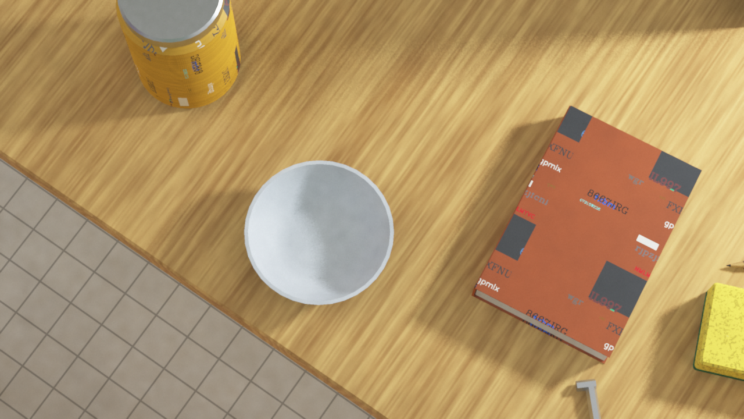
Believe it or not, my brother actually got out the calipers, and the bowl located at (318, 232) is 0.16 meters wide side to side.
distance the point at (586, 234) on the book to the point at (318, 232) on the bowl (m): 0.29
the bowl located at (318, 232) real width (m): 0.16
